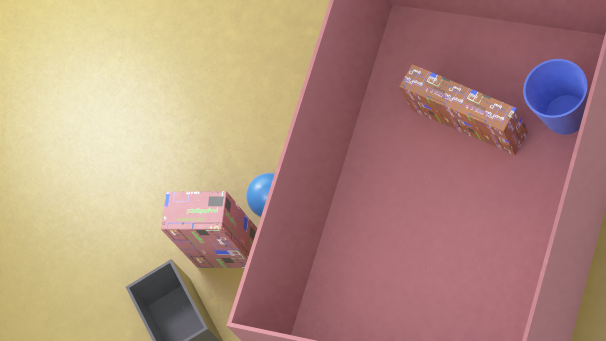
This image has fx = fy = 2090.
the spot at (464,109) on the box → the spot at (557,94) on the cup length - 0.15 m
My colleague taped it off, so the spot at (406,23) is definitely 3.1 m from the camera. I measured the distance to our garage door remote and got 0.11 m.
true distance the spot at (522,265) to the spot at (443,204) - 0.15 m
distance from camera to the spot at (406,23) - 3.1 m
